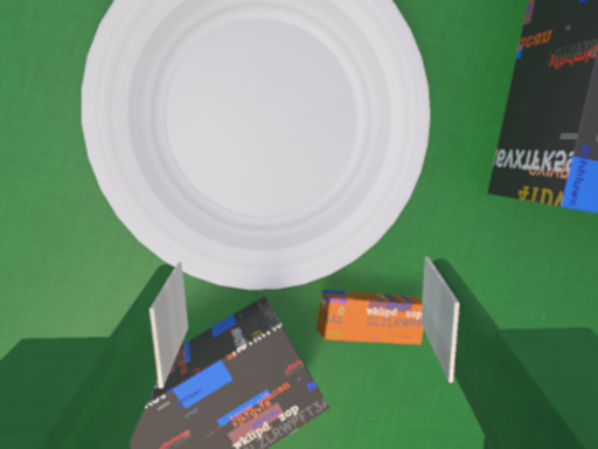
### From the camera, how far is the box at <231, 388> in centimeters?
About 31.6 cm

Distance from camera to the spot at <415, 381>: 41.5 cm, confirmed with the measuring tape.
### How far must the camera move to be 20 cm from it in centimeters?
21.5 cm

